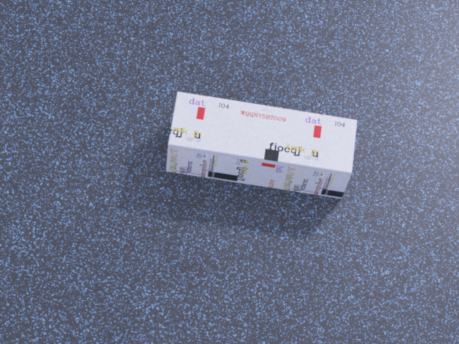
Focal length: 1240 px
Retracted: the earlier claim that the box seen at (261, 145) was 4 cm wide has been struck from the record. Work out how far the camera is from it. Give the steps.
True span ≈ 9.2 cm
Edge pixels: (255, 185), (268, 106)
Apparent span = √((268 − 255)² + (185 − 106)²) = 80 px
Depth = focal length × true span ÷ apparent span = 1240 × 9.2 ÷ 80 = 142.6 cm
